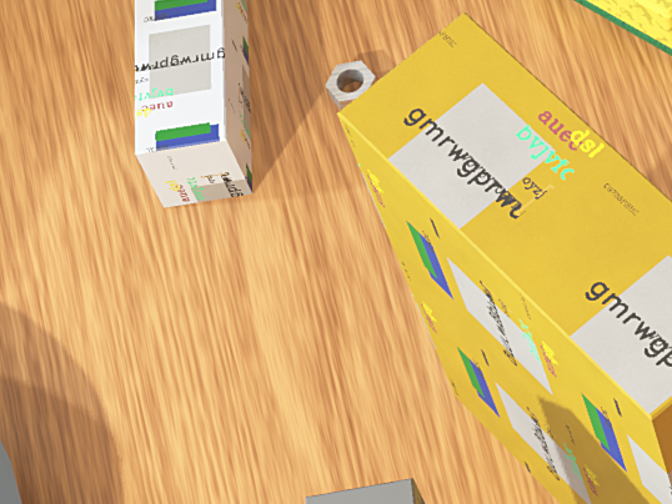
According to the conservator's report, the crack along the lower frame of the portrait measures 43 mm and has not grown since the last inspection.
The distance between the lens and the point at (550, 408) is 1038 mm.
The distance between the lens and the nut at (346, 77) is 1269 mm.
